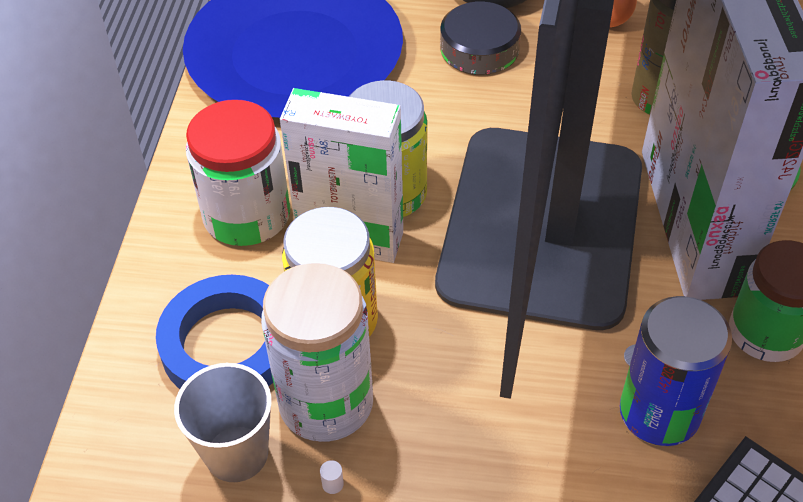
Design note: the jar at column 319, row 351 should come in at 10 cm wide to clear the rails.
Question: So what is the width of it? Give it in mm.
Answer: 76 millimetres

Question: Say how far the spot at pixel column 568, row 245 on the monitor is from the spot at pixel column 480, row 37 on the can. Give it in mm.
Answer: 267 millimetres

